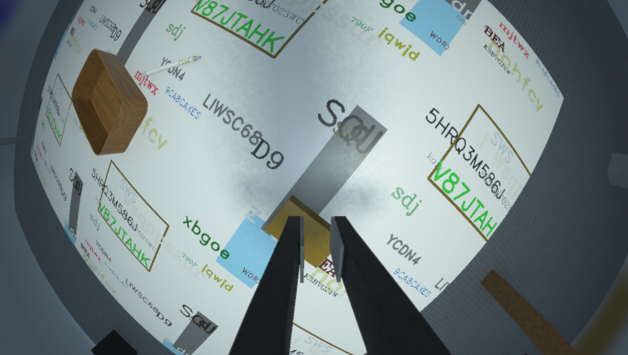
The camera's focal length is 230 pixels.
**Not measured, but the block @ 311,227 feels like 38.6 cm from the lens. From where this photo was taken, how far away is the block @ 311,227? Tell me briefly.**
About 23 cm from the camera.

